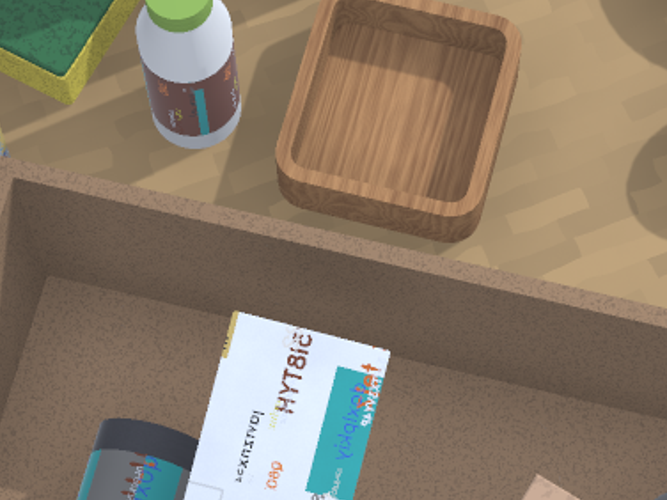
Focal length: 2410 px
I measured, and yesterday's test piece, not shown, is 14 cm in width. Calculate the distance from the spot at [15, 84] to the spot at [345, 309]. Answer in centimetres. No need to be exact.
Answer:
22 cm
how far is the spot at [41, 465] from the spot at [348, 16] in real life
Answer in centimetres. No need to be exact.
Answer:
27 cm
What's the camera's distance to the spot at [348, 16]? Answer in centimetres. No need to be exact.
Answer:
119 cm
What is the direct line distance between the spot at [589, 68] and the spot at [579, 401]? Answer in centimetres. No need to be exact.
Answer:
17 cm
